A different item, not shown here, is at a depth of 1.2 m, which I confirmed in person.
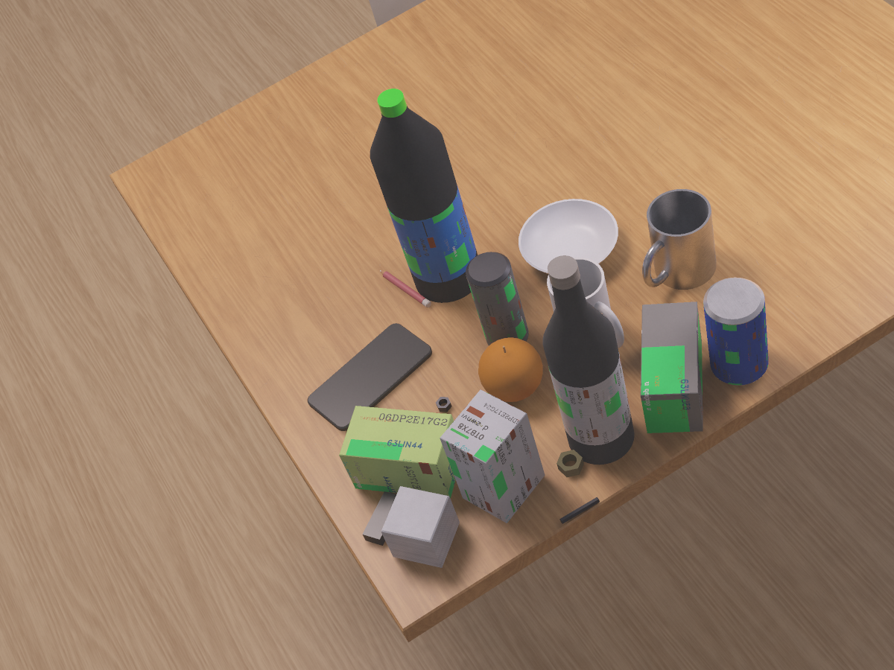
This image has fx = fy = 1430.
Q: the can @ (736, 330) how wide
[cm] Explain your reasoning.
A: Distance ≈ 157.0 cm
Edges: (707, 333), (766, 329)
Apparent span = √((766 − 707)² + (333 − 329)²) = 59 px
Actual span = distance × apparent span / focal length = 157.0 × 59 / 1430 = 6.5 cm
